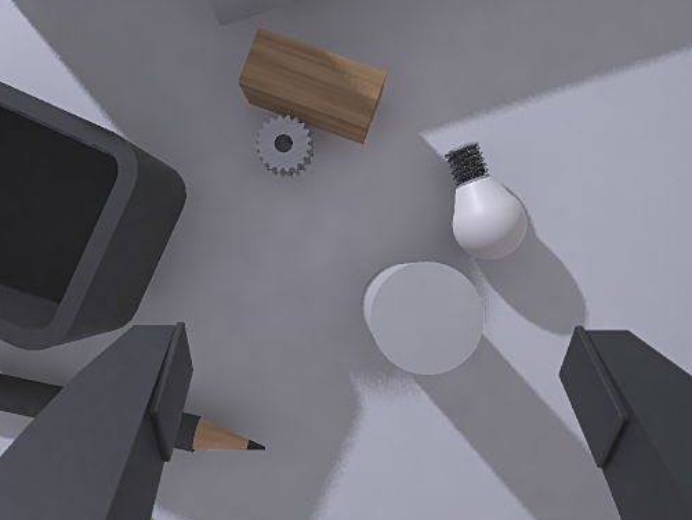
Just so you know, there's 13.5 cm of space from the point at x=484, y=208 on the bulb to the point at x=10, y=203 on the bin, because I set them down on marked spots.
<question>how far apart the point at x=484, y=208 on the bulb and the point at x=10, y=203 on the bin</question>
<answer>I get 13.5 cm.</answer>
